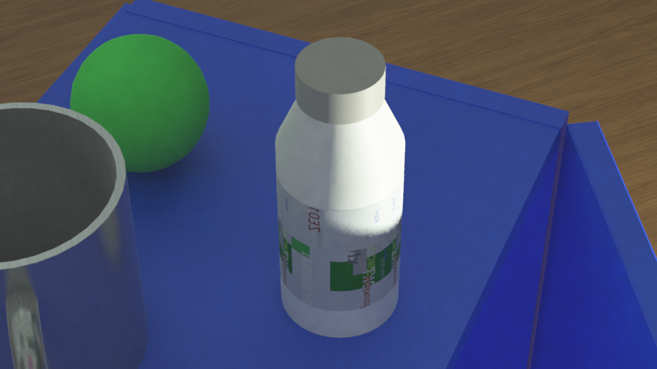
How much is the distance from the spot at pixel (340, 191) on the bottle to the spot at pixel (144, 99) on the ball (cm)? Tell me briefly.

Around 11.5 centimeters, point to point.

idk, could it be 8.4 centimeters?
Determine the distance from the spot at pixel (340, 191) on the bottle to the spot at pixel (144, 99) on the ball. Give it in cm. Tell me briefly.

Looks like 11.5 centimeters.

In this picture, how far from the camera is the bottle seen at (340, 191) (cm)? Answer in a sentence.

The bottle seen at (340, 191) sits about 47.8 centimeters away.

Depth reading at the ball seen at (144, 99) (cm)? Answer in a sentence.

It's roughly 55.7 centimeters from the lens.

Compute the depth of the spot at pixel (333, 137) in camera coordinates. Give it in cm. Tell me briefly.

Estimated at 47.1 centimeters.

